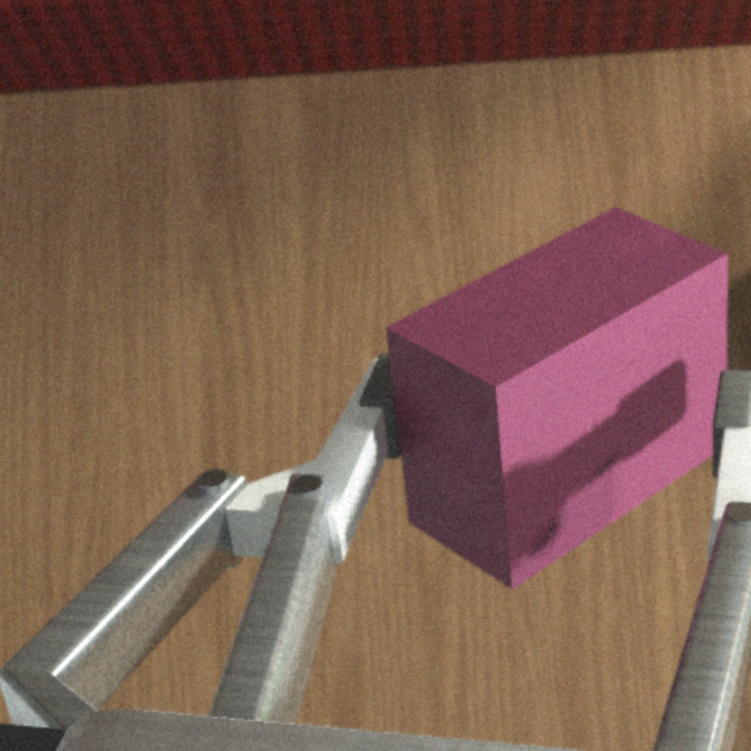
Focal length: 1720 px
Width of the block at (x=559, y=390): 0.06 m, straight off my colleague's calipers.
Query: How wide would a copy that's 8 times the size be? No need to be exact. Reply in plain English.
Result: Going by the figure you gave, it's 0.48 m.
